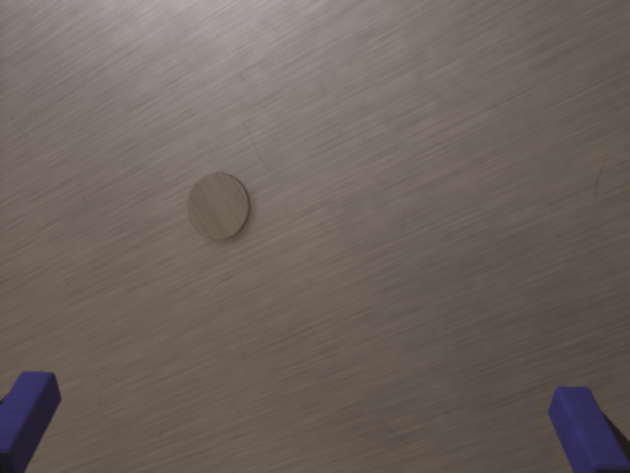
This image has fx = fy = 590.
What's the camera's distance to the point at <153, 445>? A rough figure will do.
23 cm
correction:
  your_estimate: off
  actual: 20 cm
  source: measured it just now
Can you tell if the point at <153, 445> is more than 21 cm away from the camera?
No
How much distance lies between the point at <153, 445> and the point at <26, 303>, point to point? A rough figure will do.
7 cm
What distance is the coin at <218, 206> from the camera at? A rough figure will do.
19 cm
